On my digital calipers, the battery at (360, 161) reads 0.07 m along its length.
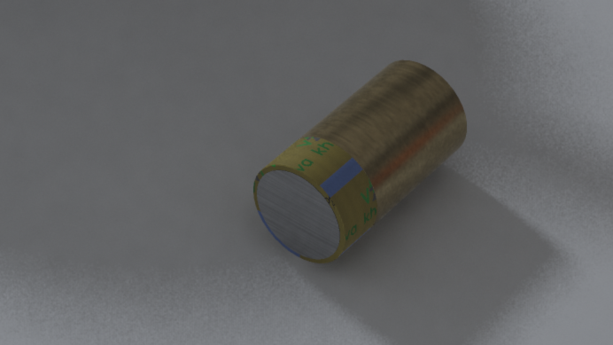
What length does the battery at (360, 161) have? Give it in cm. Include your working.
Physical size ≈ 7.0 cm (as stated)
Answer: 7.0 cm
